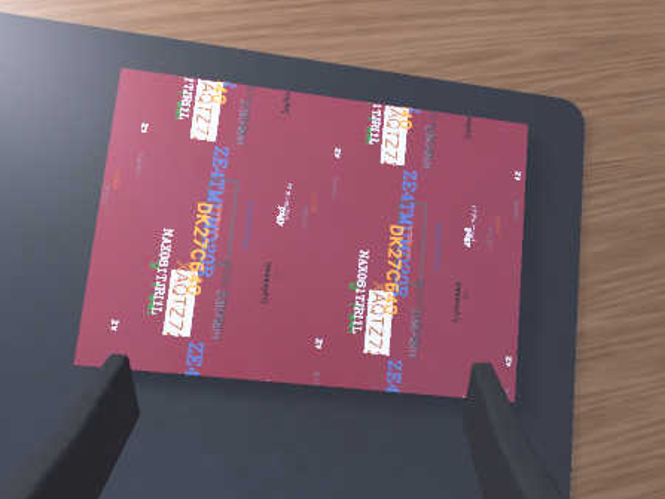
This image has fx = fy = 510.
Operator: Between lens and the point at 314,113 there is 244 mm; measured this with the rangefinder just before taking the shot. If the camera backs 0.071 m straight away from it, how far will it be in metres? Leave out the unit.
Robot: 0.315
